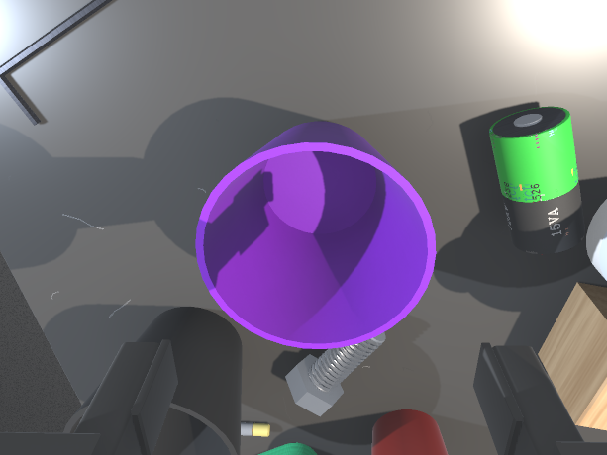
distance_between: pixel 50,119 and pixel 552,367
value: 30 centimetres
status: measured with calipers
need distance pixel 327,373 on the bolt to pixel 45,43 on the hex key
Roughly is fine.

22 centimetres.

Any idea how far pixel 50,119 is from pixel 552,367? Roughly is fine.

30 centimetres.

